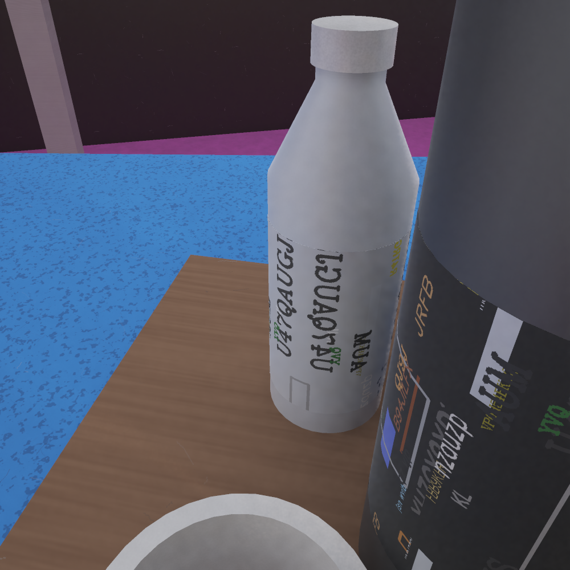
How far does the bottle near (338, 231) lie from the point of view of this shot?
I'd say 19.1cm.
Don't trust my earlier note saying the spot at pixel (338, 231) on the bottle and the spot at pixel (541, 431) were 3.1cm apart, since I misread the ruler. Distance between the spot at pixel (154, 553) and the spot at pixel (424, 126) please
309.8cm
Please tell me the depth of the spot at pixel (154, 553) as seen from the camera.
16.7cm.
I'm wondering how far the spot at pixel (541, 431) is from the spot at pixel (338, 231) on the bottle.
Around 10.6cm.
